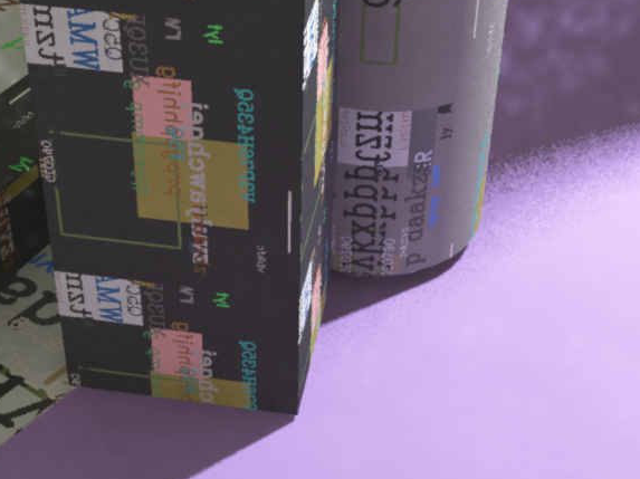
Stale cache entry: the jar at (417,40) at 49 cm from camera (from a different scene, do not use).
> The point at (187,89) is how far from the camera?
Approximately 34.2 cm
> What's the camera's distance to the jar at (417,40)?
Approximately 40.2 cm
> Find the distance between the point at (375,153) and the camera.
Approximately 42.7 cm
